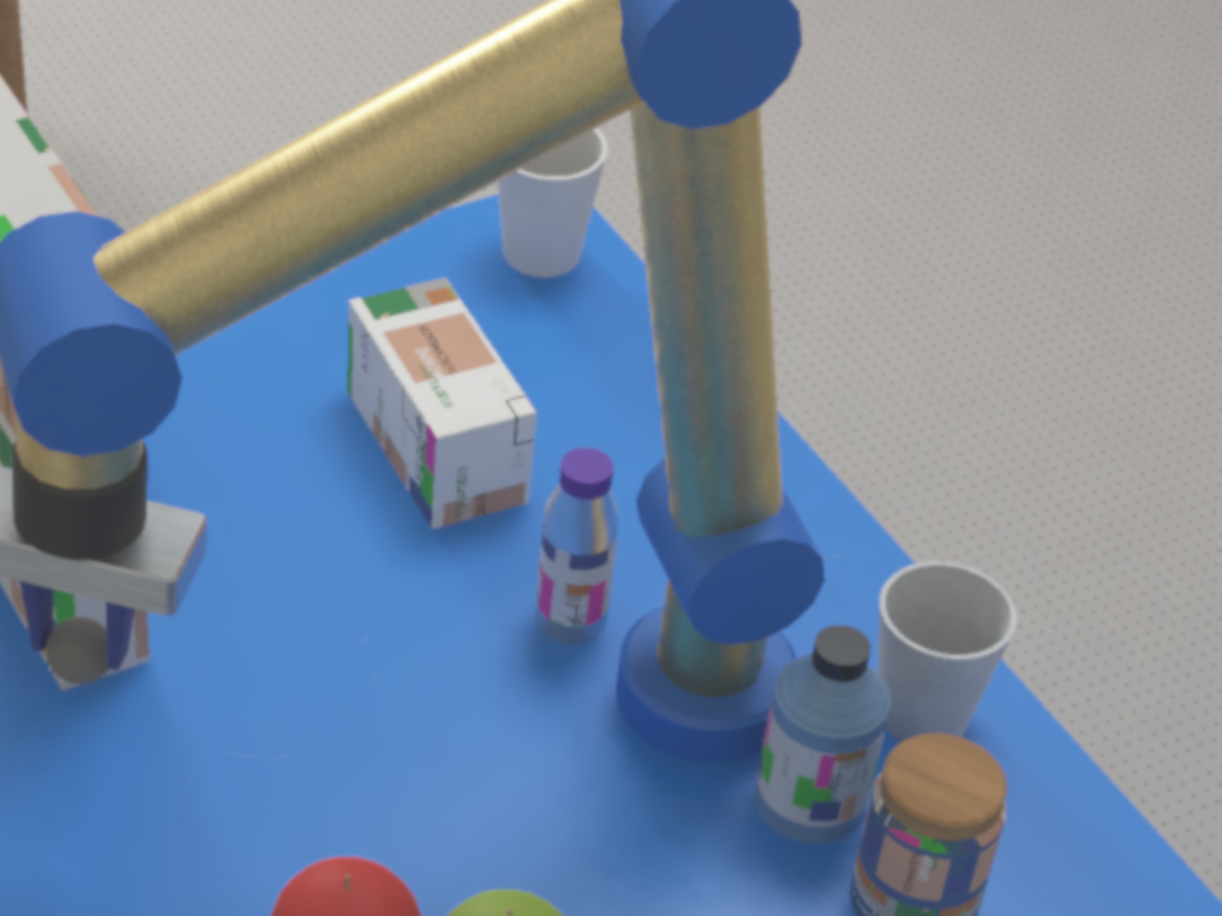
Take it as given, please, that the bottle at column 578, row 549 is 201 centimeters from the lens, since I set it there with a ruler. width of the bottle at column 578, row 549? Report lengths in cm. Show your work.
Depth ≈ 201.0 cm, as given
Edges: (541, 541), (614, 549)
Size in the image = √((614 - 541)² + (549 - 541)²) = 73 px
Focal length ≈ 2760 px
True size = depth · size in the image / focal length = 201.0 · 73 / 2760 = 5.3 cm
